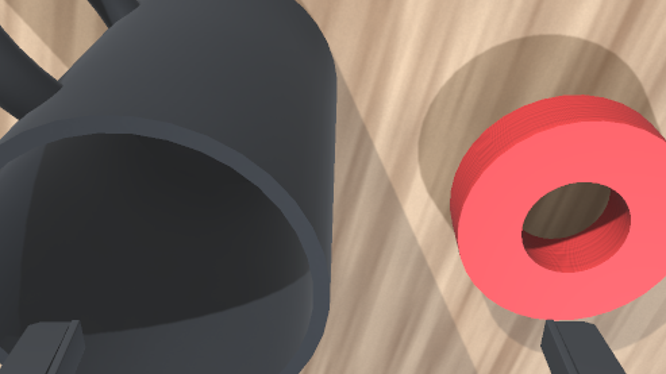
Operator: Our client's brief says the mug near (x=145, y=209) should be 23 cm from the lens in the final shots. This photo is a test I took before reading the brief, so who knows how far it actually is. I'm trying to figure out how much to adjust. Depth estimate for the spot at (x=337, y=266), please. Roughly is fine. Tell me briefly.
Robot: The distance between the lens and the spot at (x=337, y=266) is 24 cm.
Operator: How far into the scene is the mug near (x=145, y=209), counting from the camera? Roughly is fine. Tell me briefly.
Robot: The distance between the lens and the mug near (x=145, y=209) is 20 cm.
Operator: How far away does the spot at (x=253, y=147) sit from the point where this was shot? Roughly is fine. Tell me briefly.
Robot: The camera sees the spot at (x=253, y=147) at a depth of 12 cm.
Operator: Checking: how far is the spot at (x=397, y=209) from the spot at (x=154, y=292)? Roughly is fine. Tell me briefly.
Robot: The Euclidean distance from the spot at (x=397, y=209) to the spot at (x=154, y=292) measures 9 cm.
